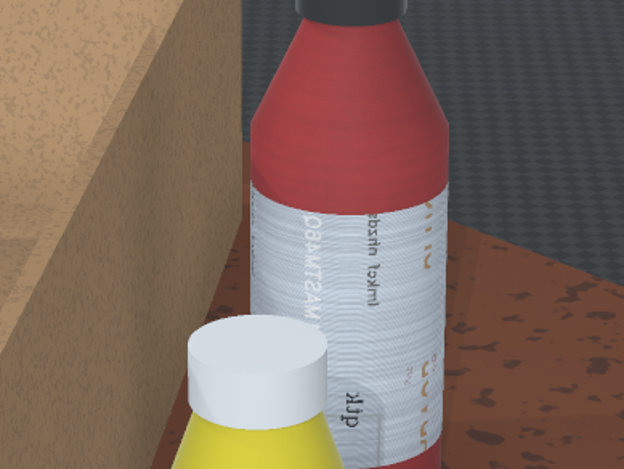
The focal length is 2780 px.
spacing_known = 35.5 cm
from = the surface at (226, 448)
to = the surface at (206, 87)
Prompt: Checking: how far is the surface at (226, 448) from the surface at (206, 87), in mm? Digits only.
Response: 355

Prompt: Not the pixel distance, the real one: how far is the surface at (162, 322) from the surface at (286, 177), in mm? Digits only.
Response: 103

